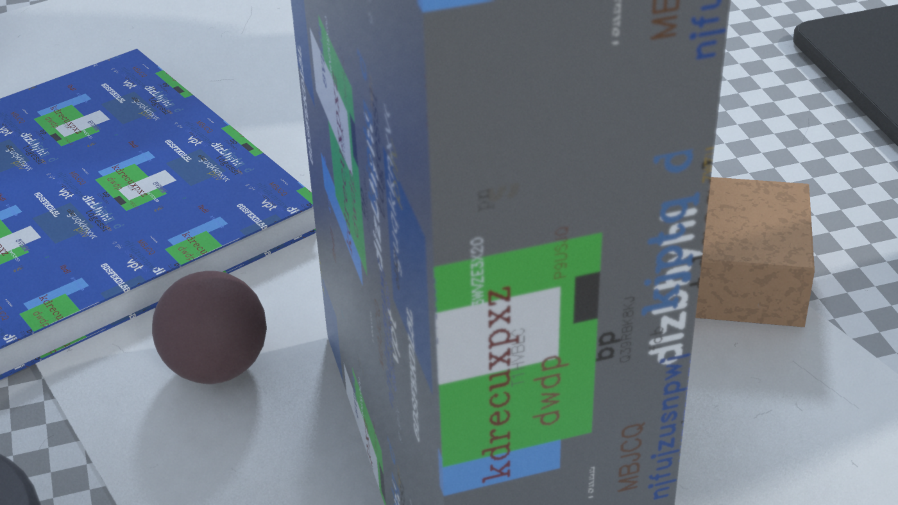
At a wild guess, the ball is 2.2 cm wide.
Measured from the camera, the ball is 46.8 cm away.
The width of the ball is 3.9 cm.
